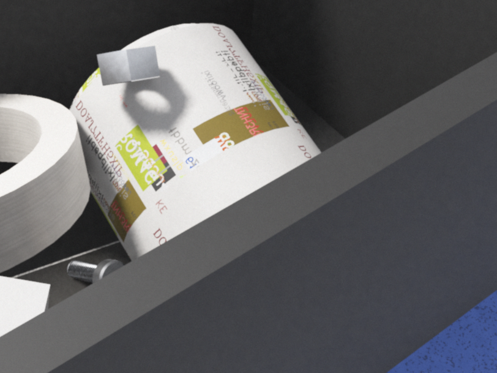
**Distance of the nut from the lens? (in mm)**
222 mm

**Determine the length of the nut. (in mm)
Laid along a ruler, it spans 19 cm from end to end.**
Roughly 19 mm. The 19 cm figure must have the wrong number or unit.

